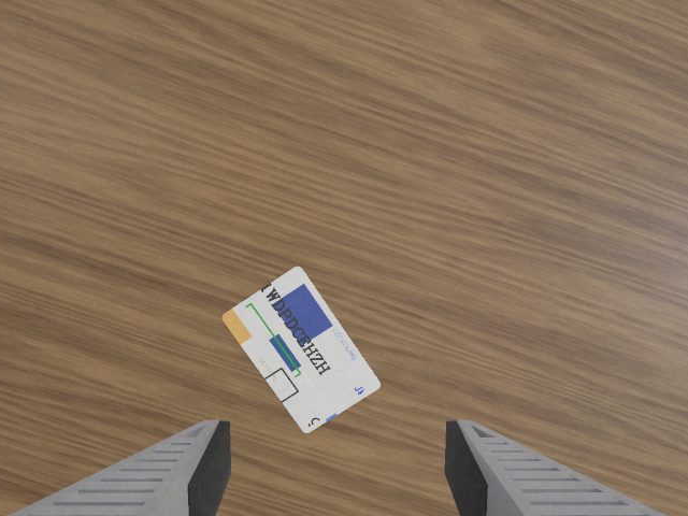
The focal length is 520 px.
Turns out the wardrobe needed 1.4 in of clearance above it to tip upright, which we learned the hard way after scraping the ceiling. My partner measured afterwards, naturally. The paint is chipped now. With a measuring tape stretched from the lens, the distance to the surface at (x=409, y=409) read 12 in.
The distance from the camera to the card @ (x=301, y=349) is 12 in.
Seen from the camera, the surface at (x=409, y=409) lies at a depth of 12 in.
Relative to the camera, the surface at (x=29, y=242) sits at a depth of 11 in.
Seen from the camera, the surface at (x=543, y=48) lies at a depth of 11 in.
